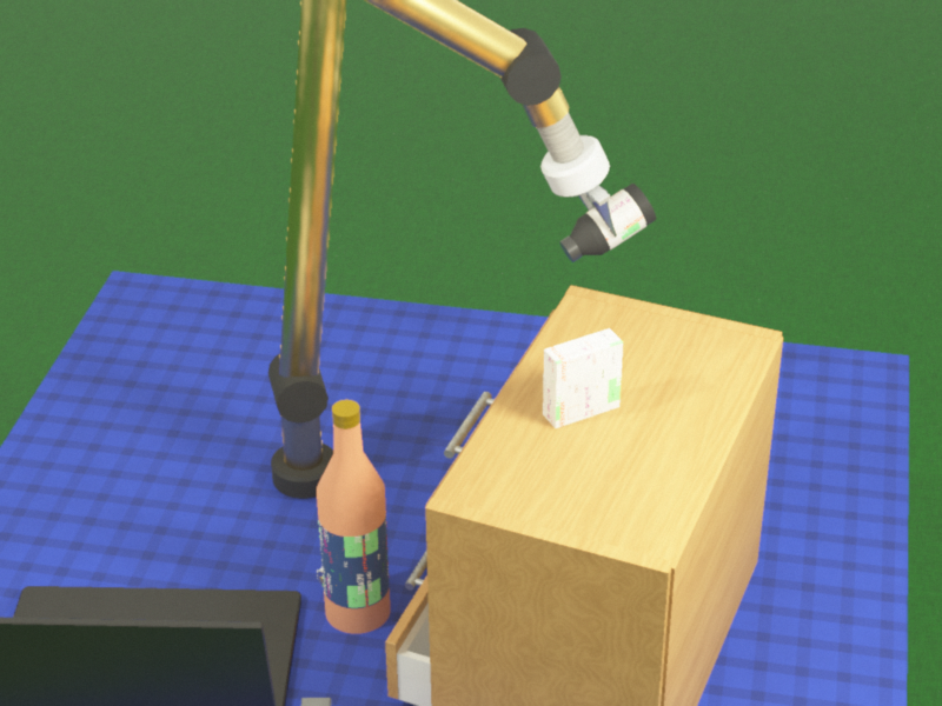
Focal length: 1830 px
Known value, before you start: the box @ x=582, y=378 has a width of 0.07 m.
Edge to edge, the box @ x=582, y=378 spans 0.07 m.
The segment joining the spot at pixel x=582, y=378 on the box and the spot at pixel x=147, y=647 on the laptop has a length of 0.43 m.
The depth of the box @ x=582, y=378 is 1.55 m.
